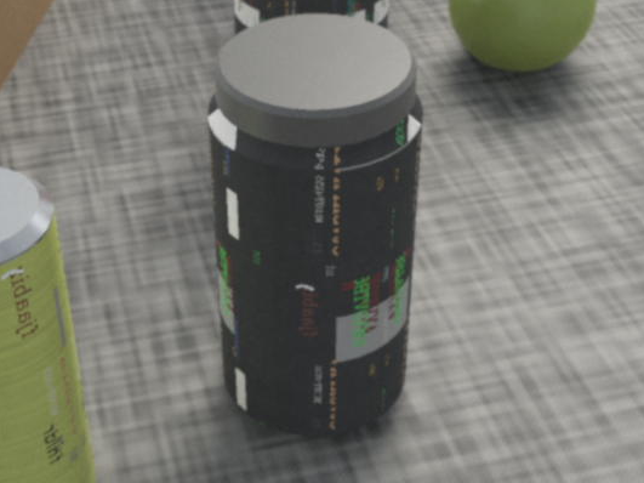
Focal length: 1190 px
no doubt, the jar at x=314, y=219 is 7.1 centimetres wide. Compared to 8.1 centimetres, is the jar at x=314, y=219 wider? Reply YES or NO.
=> NO
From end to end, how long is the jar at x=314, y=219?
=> ~15.9 centimetres
